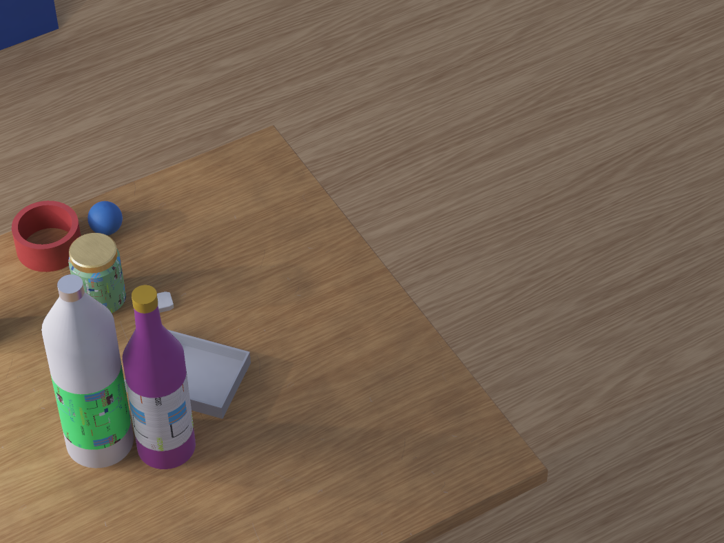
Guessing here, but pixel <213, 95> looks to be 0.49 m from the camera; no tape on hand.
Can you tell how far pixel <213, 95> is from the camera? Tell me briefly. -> I'd estimate 3.96 m.
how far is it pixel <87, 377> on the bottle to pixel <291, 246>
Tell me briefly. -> Roughly 0.49 m in a straight line.
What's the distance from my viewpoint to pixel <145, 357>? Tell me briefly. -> Maybe 2.3 m.
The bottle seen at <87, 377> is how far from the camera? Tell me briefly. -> That's 2.31 m.
